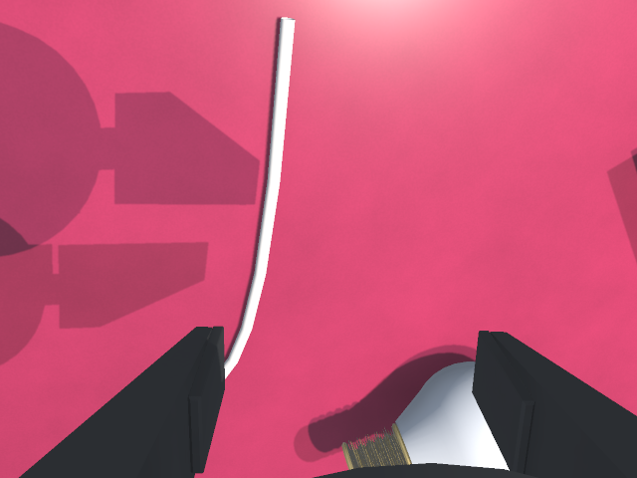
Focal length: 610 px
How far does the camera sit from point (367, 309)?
25.9 centimetres
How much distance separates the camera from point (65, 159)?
20.2 centimetres
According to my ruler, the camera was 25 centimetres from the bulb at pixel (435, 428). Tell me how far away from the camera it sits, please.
25 centimetres
